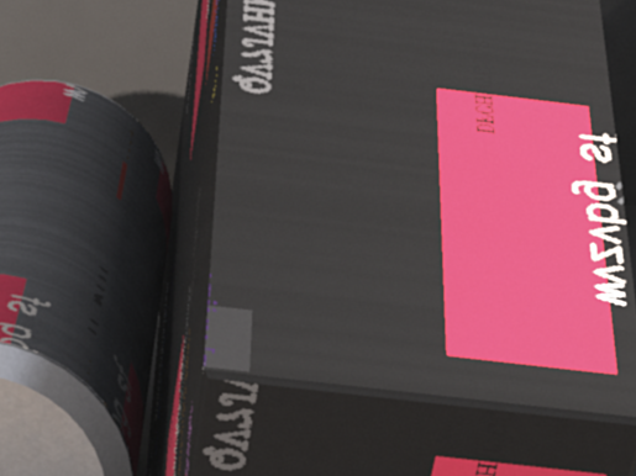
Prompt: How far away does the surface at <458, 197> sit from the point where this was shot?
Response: 40.4 cm

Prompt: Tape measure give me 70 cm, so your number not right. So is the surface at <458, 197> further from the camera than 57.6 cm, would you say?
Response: yep

